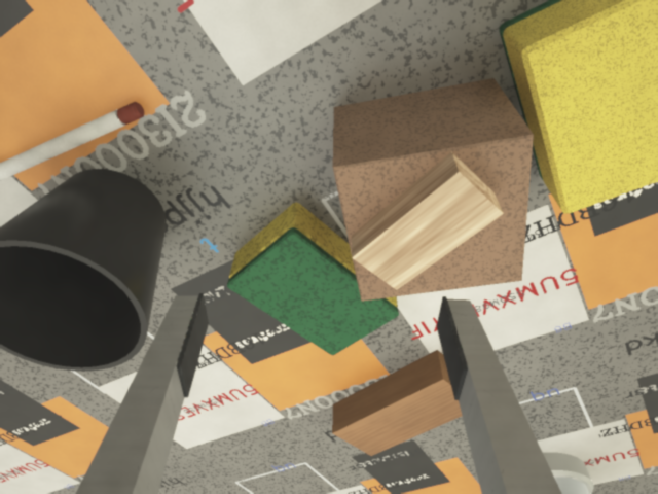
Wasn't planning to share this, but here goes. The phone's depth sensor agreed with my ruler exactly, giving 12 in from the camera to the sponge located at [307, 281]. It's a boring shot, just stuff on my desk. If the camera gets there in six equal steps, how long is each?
2 in
